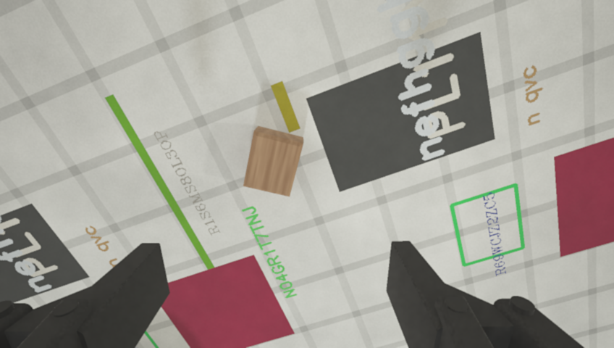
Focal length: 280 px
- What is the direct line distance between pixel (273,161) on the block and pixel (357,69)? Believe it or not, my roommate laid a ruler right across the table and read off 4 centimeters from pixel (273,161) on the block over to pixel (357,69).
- 4 centimeters
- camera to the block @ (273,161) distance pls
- ~8.8 centimeters
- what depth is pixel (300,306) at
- ~12.2 centimeters
